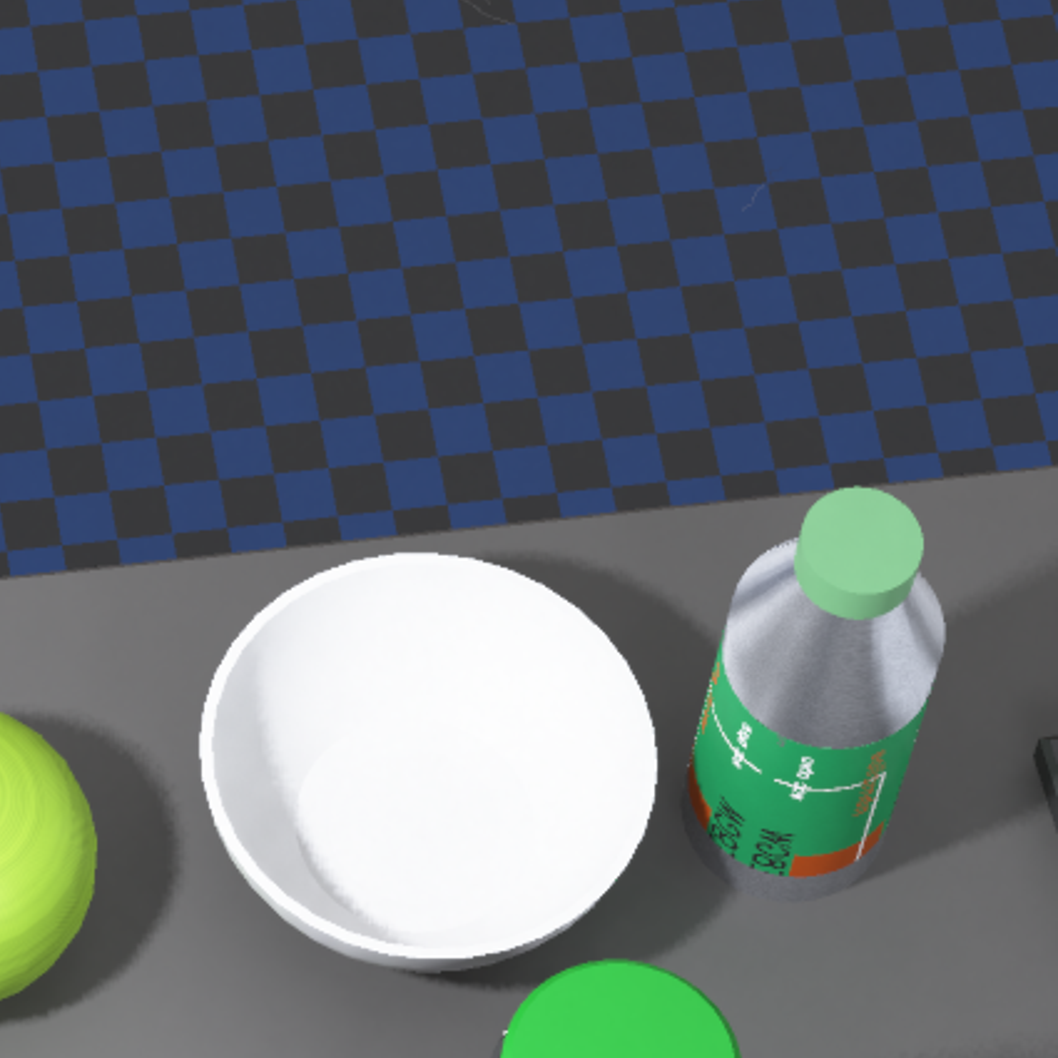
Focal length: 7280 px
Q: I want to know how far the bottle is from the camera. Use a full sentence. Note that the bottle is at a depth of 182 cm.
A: The bottle has a depth from the camera of 182 cm.
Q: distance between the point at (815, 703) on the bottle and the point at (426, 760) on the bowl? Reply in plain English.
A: Straight-line distance, the point at (815, 703) on the bottle to the point at (426, 760) on the bowl: 14 cm.
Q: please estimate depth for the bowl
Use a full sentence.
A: The camera is separated from the bowl by 193 cm.
